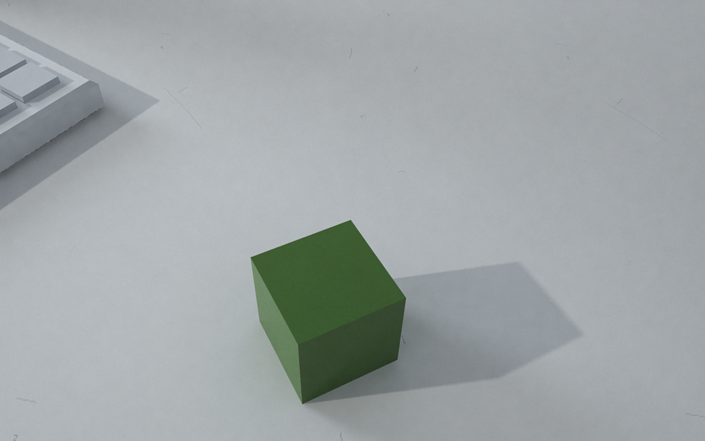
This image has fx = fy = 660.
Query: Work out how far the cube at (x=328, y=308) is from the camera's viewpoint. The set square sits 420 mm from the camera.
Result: 164 mm
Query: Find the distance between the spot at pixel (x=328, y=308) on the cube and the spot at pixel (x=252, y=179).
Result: 87 mm
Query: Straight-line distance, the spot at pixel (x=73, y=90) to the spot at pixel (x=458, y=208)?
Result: 150 mm
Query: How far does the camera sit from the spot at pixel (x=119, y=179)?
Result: 235 mm
